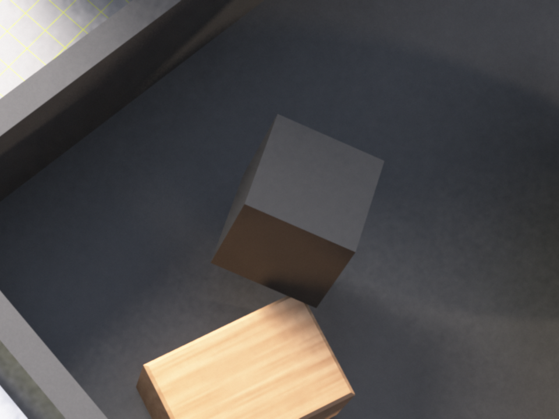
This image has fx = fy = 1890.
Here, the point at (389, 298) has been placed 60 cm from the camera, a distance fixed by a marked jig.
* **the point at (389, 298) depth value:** 60 cm
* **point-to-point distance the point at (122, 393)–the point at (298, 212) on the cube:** 9.1 cm
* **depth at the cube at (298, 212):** 53.2 cm
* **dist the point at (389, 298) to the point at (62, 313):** 10.4 cm
